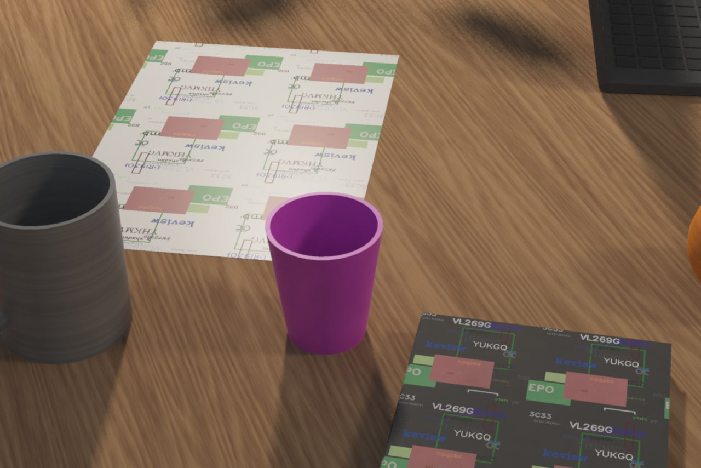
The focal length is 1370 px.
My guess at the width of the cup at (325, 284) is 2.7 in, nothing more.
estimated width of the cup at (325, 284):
2.4 in
